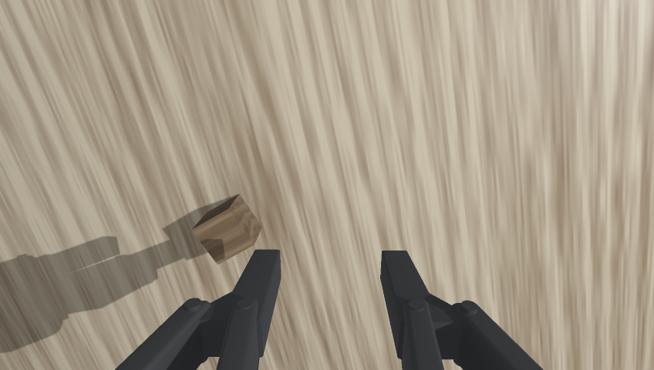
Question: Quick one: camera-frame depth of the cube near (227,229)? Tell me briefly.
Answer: About 236 mm.

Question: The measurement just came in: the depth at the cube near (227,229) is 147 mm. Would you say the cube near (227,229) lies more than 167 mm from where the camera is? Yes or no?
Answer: No.

